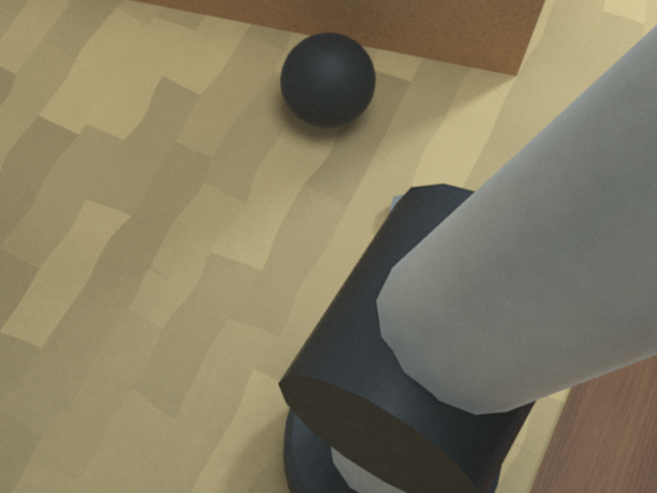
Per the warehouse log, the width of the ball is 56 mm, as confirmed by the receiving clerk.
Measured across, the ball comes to 56 mm.
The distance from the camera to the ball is 593 mm.
